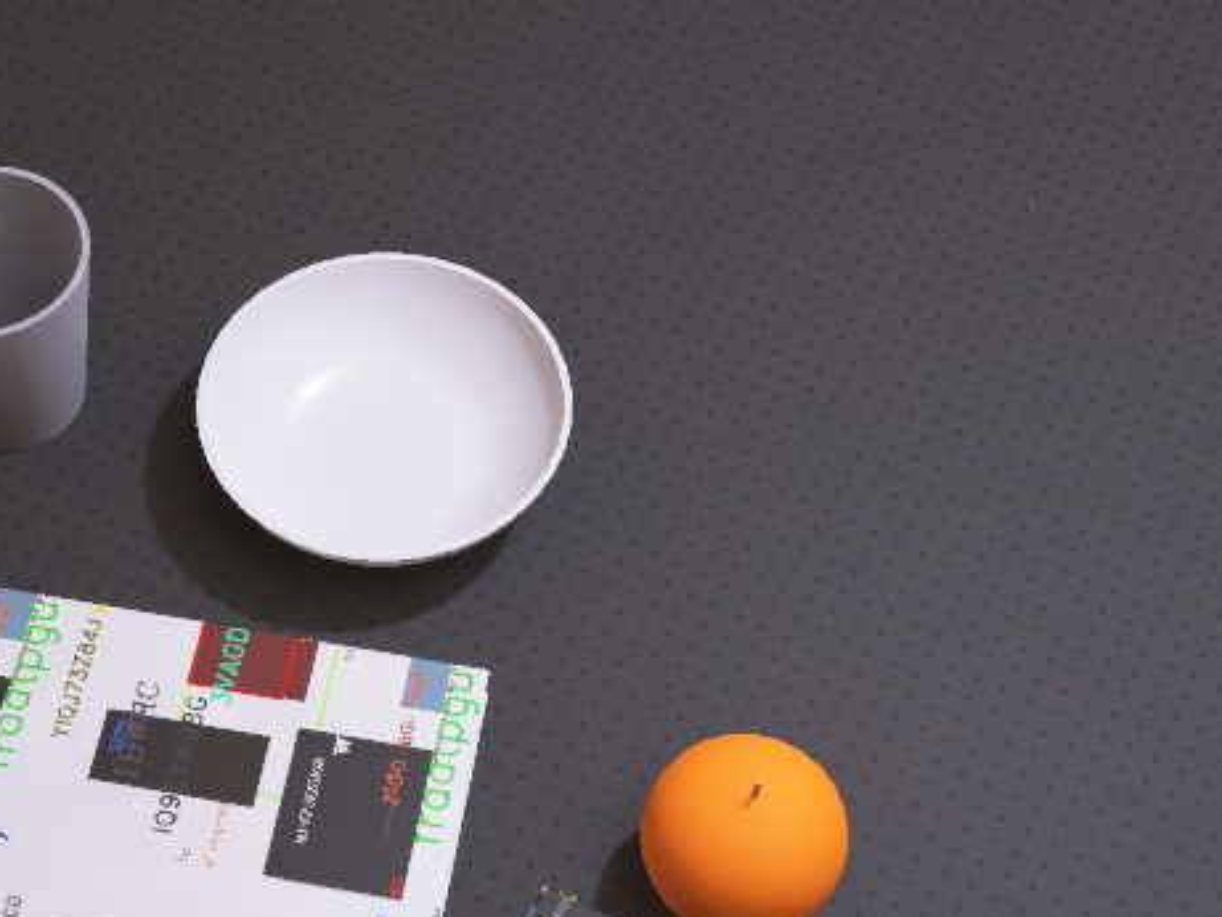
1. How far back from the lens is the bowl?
The z-distance from the camera to the bowl is 98.6 centimeters.
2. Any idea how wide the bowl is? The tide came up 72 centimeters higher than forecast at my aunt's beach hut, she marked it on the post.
Measured across, the bowl comes to 14.8 centimeters.
